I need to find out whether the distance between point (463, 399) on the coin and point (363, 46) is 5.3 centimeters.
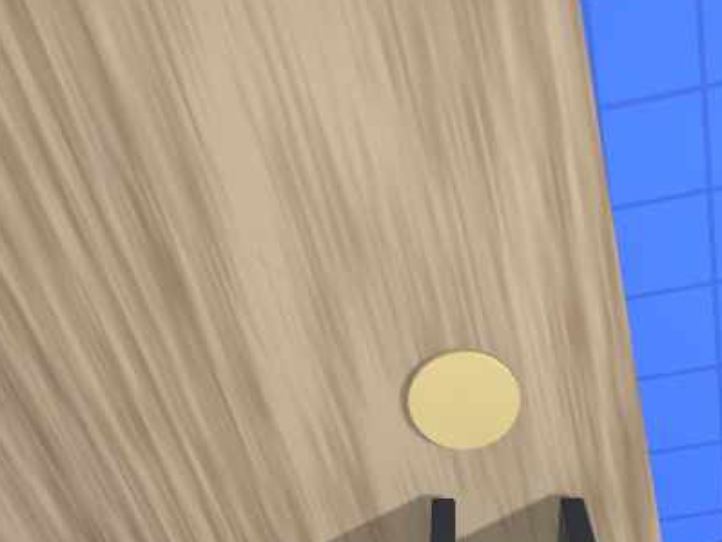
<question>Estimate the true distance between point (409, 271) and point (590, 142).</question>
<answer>3.5 centimeters</answer>
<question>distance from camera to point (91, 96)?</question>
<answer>10.7 centimeters</answer>
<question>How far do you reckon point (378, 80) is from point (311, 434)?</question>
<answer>6.4 centimeters</answer>
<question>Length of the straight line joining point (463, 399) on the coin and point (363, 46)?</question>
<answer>6 centimeters</answer>
